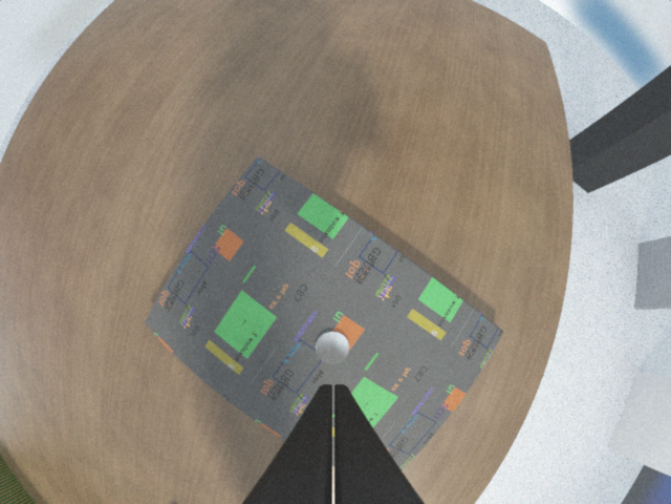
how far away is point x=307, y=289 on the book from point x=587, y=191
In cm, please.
175.8 cm
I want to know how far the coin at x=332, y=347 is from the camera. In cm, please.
14.6 cm
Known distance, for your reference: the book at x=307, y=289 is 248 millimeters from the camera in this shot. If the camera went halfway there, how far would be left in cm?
12.4 cm
